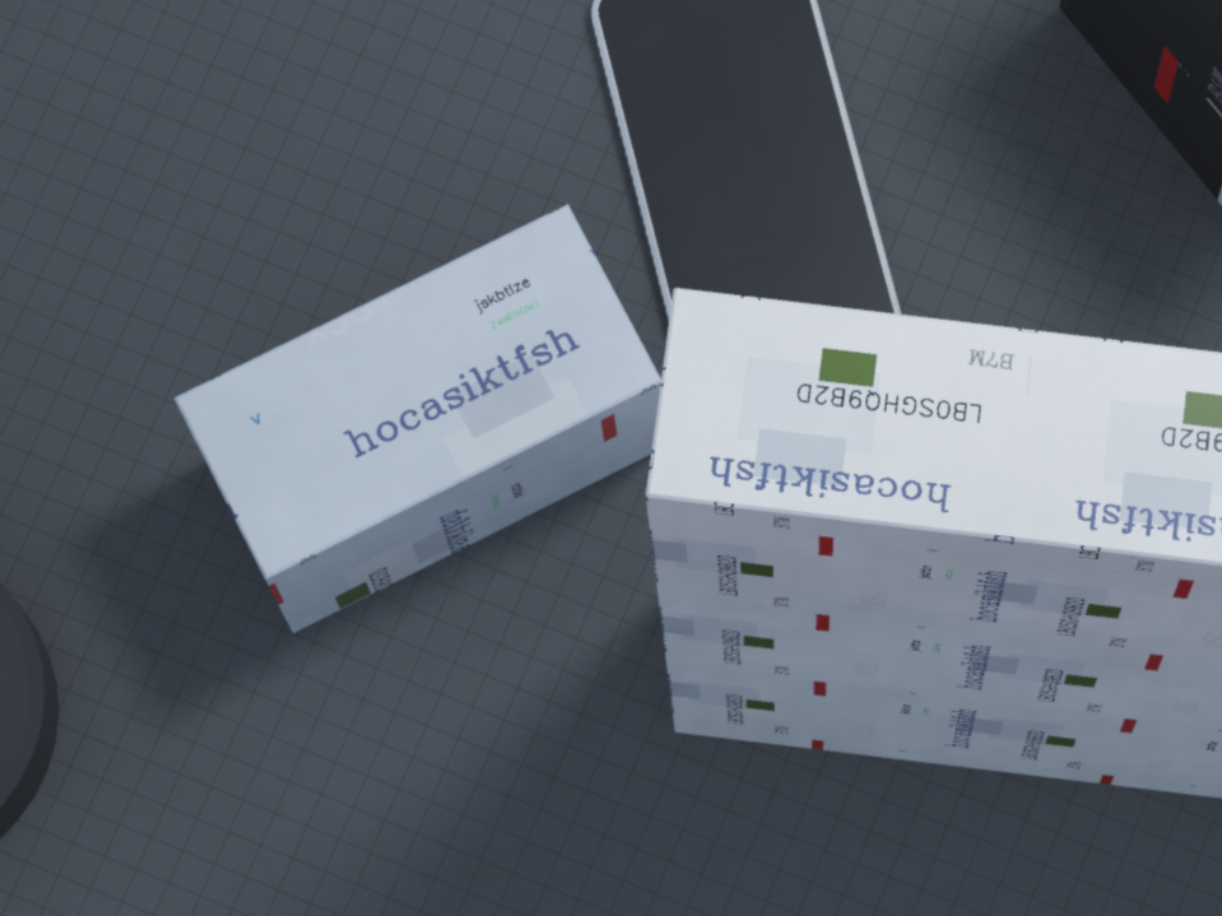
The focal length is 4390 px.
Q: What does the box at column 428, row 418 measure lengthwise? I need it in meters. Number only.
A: 0.13
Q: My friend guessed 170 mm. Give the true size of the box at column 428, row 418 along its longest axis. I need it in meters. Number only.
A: 0.13
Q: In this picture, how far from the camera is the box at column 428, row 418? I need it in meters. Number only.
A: 1.28
